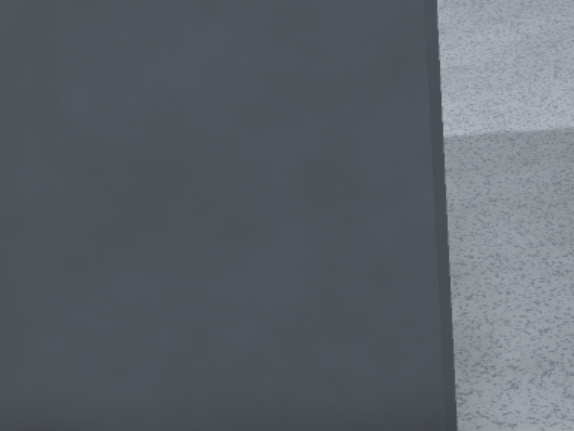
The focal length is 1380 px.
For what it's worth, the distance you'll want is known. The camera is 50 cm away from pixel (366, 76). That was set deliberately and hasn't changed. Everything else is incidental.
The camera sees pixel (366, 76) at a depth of 50 cm.
